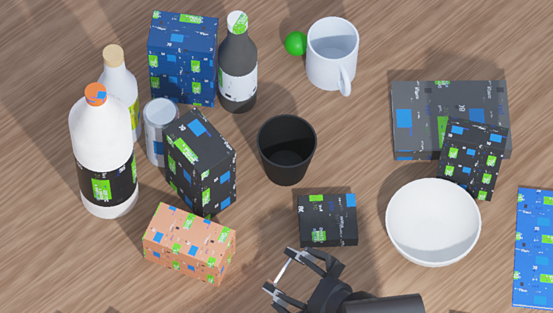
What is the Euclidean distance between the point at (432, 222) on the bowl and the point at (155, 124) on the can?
0.45m
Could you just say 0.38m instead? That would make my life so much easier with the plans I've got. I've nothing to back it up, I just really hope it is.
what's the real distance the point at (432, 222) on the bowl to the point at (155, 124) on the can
0.45m
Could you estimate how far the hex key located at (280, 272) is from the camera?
2.63m
